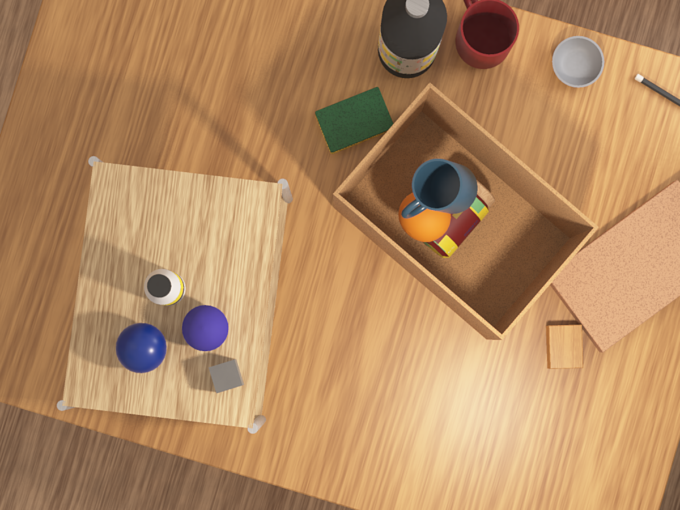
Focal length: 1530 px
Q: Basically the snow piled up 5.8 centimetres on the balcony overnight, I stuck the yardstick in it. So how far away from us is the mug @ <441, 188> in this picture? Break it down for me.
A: Actual size ≈ 9.0 cm
Edge pixels: (413, 189), (476, 182)
Apparent size = √((476 − 413)² + (189 − 182)²) = 63 px
Depth = focal length × actual size / apparent size = 1530 × 9.0 / 63 = 218.6 cm
